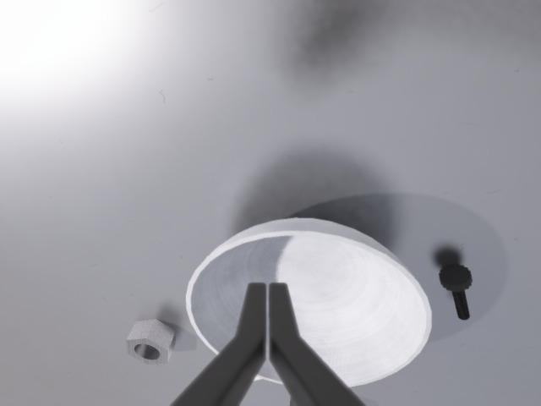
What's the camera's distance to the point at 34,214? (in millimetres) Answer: 264 mm.
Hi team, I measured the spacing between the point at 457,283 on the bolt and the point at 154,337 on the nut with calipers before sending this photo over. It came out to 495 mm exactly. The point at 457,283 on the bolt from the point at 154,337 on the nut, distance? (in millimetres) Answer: 495 mm.
